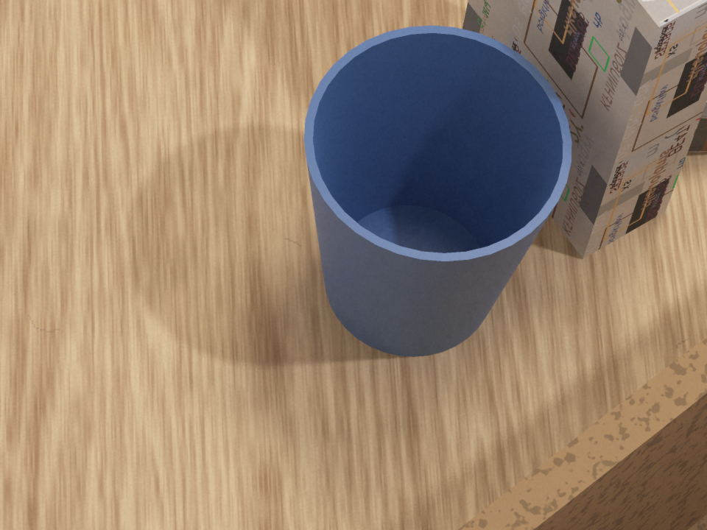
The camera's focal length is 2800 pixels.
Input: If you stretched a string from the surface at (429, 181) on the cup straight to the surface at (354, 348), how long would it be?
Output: 6.7 cm
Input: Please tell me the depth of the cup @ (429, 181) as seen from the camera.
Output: 102.1 cm
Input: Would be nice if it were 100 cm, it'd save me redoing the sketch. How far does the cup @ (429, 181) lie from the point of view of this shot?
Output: 102.1 cm
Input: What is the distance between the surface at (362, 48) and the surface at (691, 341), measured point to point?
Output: 17.5 cm
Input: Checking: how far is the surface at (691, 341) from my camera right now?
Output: 102.3 cm
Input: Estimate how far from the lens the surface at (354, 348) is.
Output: 101.1 cm
